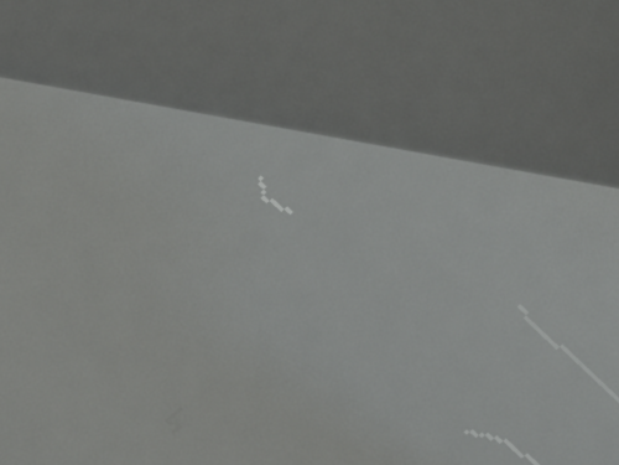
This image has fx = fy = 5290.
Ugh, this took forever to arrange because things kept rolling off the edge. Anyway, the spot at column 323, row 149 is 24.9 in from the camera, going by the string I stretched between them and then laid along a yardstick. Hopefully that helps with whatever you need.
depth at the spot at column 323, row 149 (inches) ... 24.9
